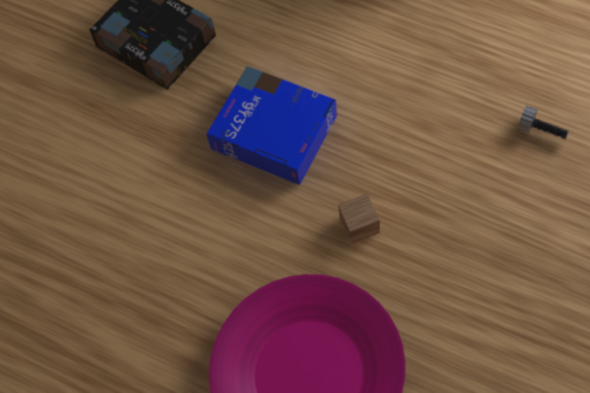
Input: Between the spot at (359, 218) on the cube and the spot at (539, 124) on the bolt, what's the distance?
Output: ~18.2 cm
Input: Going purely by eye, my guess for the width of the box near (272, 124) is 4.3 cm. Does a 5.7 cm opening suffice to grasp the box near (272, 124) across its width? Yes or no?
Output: No.
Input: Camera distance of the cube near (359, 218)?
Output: Around 90 cm.
